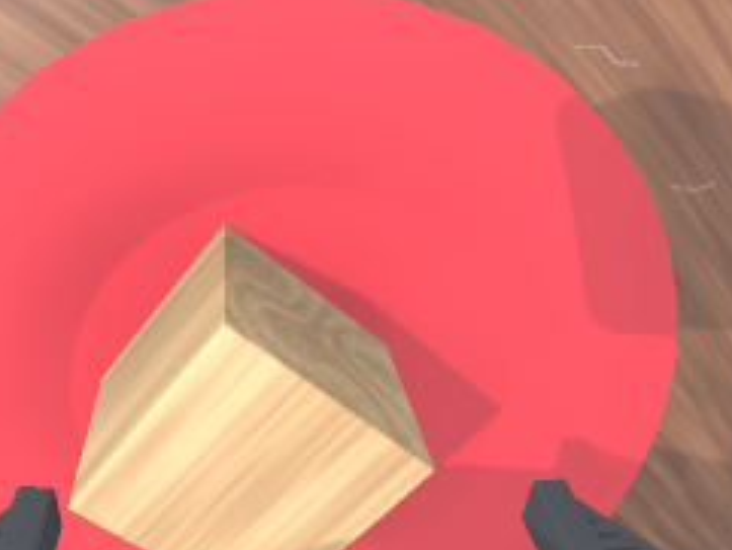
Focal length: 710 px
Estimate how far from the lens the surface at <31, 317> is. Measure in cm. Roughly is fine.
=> around 14 cm
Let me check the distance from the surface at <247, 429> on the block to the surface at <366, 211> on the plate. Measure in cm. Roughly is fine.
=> around 6 cm
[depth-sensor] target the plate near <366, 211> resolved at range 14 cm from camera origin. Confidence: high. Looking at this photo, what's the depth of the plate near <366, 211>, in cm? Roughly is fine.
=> 14 cm
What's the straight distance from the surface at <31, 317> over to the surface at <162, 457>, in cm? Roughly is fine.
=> around 5 cm
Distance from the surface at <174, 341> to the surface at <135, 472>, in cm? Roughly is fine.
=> around 2 cm
